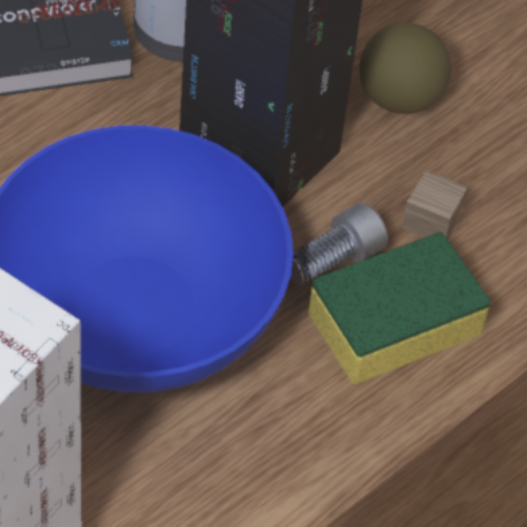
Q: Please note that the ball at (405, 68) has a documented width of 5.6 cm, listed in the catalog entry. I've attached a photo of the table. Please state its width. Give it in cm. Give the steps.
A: True span ≈ 5.6 cm (as stated)
So the width is 5.6 cm.
